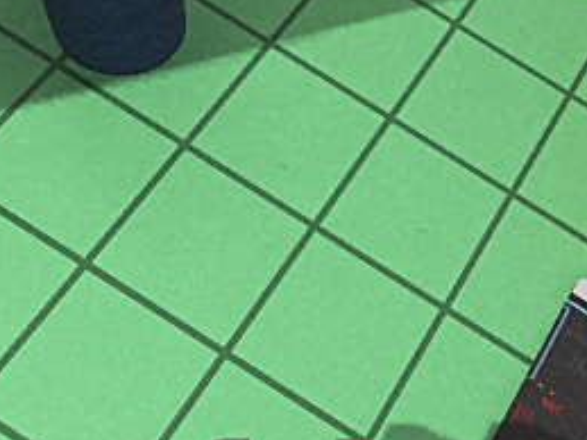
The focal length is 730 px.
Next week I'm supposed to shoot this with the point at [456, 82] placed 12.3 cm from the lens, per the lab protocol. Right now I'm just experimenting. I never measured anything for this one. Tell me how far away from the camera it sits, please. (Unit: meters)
Around 0.169 m.
